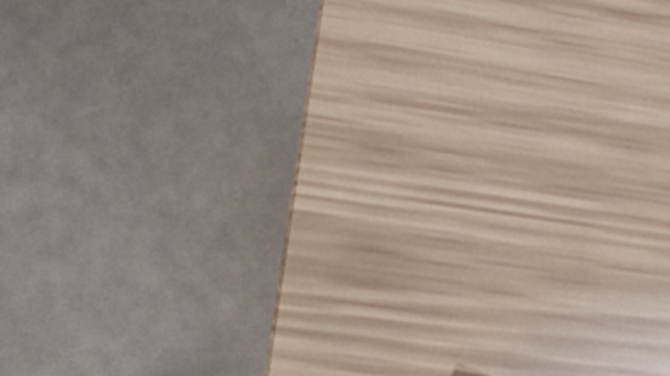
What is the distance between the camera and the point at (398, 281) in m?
0.194
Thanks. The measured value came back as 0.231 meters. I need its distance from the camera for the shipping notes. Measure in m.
0.231
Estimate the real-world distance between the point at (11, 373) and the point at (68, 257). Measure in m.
0.288
